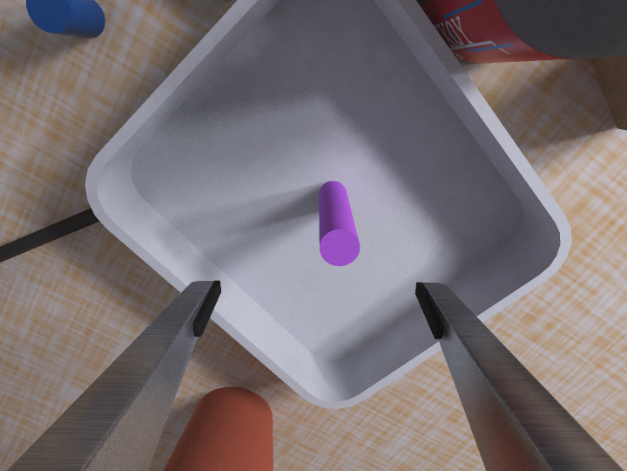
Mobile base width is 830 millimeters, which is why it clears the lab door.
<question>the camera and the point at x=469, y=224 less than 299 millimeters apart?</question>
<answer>Yes</answer>
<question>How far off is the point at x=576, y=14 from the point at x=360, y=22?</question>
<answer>About 121 millimeters</answer>
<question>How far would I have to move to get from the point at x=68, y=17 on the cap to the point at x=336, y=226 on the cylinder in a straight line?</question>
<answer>About 151 millimeters</answer>
